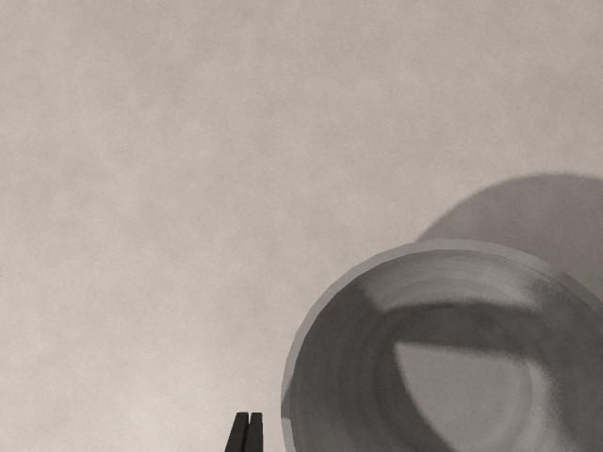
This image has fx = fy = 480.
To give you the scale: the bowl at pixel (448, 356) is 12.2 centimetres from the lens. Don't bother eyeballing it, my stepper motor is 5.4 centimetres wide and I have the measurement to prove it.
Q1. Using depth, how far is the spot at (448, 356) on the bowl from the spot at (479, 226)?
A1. 3.5 centimetres

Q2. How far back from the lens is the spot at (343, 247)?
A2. Depth: 13.4 centimetres.

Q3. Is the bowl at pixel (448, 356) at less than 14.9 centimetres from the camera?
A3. Yes.

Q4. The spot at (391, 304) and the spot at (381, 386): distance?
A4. 2.3 centimetres

